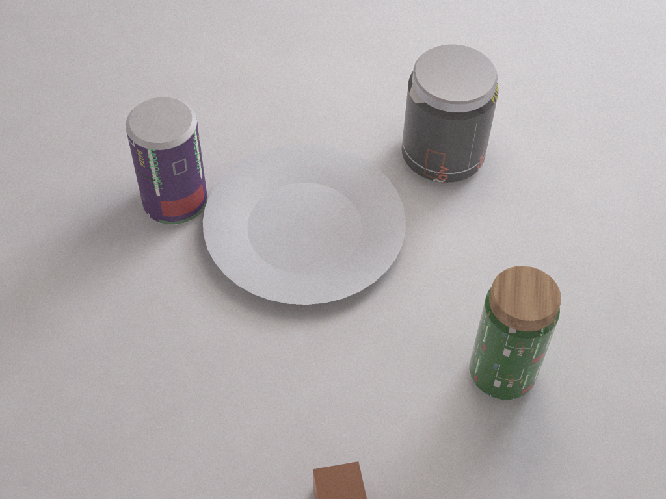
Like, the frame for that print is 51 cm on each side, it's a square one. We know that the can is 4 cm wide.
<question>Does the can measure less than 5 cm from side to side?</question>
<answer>yes</answer>
